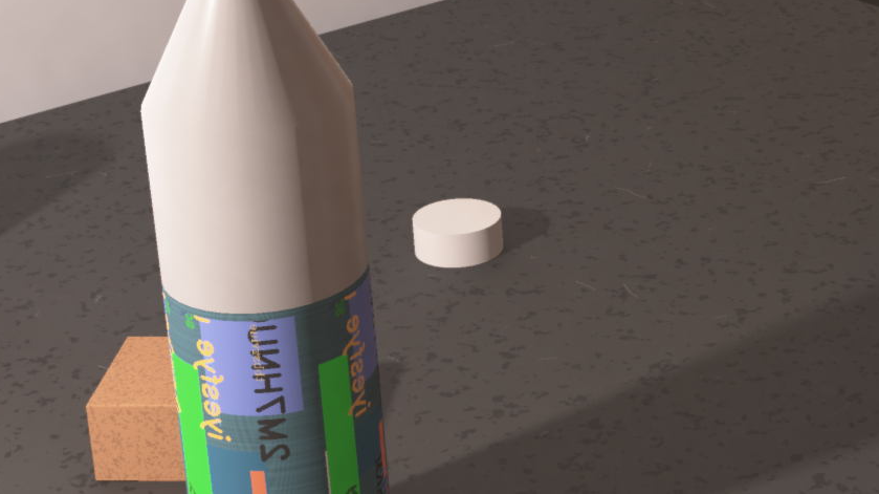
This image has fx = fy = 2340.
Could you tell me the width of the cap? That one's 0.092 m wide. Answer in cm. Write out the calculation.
True span = 9.2 cm (from the question)
So the width is 9.2 cm.
